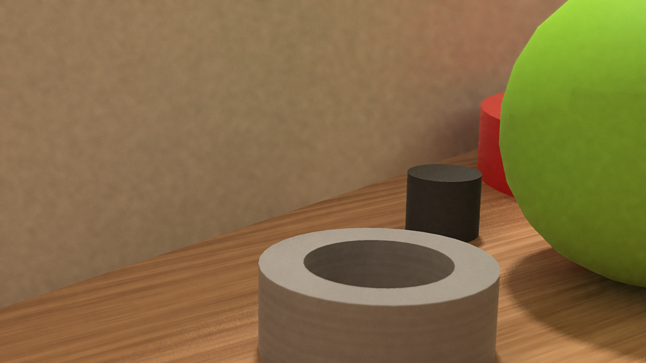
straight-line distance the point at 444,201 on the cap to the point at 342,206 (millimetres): 49
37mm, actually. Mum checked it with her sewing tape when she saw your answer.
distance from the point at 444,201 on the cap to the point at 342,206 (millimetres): 37
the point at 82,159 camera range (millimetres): 203
